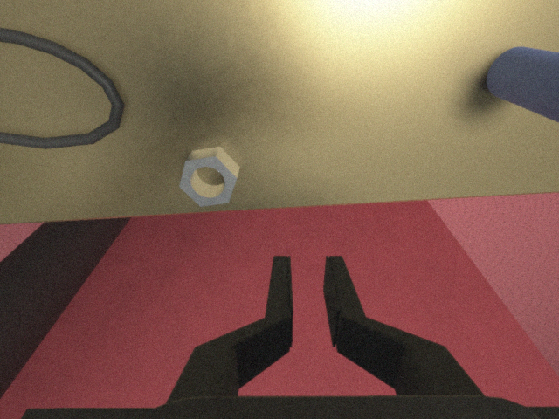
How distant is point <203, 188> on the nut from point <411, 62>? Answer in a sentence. Between point <203, 188> on the nut and point <411, 62>, the distance is 116 mm.
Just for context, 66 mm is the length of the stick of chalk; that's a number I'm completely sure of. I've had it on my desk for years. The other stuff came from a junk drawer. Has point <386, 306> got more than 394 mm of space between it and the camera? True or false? True.
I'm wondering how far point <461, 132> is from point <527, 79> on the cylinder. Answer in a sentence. In the real scene, point <527, 79> on the cylinder and point <461, 132> are separated by 42 mm, point to point.
